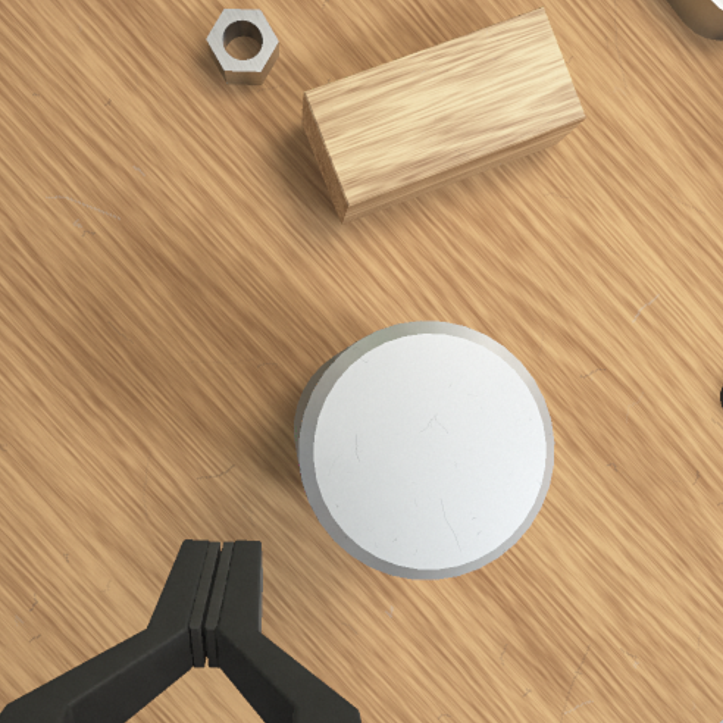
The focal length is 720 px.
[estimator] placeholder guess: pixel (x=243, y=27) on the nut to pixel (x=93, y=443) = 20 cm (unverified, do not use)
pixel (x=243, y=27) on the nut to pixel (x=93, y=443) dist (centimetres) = 19
